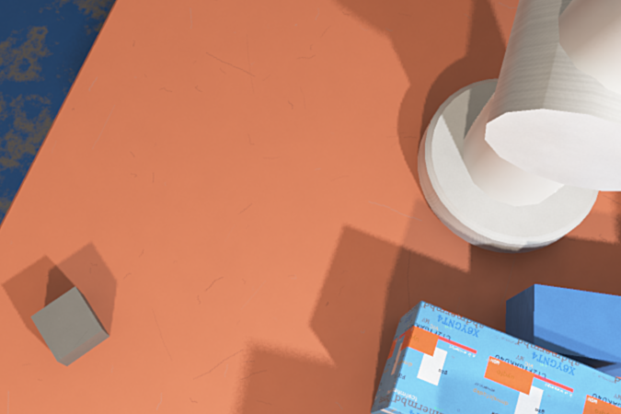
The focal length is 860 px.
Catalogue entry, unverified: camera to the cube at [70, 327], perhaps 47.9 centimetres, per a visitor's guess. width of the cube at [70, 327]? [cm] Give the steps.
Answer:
Depth: about 55.5 cm
Edges: (46, 343), (93, 311)
Span in pixels = sqrt((93 - 46)^2 + (343 - 311)^2) = 57 px
True span = depth * span in pixels / focal length = 55.5 * 57 / 860 = 3.7 cm
